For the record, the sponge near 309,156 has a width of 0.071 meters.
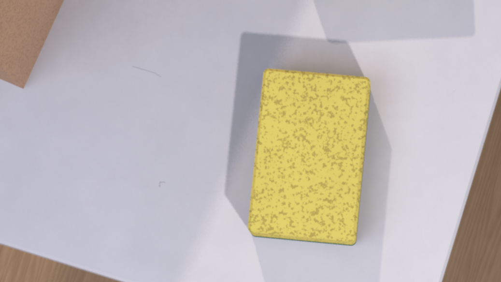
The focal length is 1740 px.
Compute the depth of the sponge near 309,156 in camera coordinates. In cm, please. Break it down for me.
Physical size: about 7.1 cm (your figure)
Edge pixels: (255, 151), (363, 161)
Apparent size = sqrt((363 - 255)^2 + (161 - 151)^2) = 108 px
Distance = focal length * physical size / apparent size = 1740 * 7.1 / 108 = 114.4 cm
